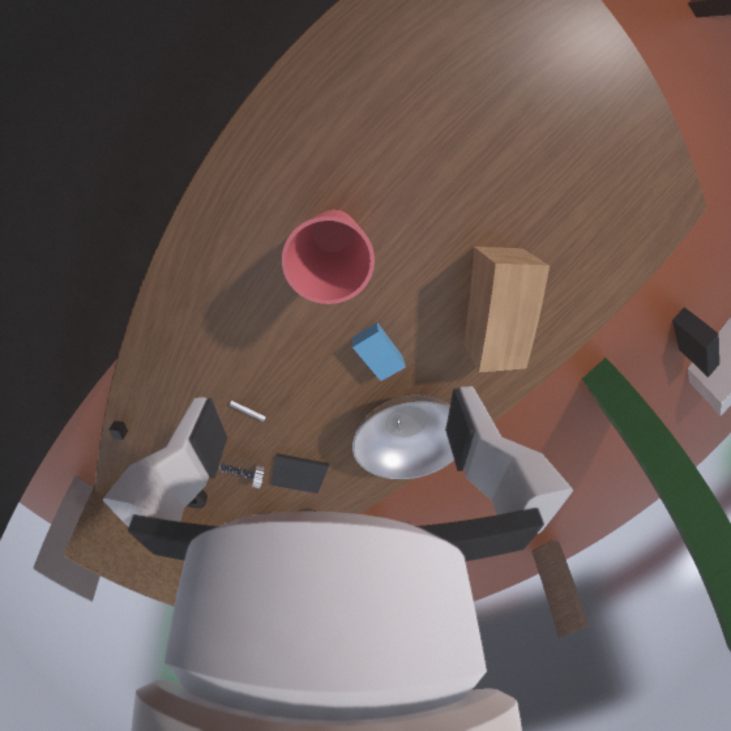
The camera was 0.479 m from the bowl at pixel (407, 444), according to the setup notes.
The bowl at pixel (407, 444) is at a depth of 0.479 m.
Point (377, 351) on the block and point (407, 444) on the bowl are 0.184 m apart.
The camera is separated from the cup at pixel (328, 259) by 0.298 m.
